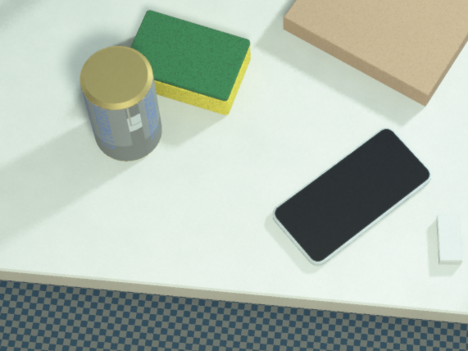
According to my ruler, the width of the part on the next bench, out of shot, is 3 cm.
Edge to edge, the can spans 6 cm.
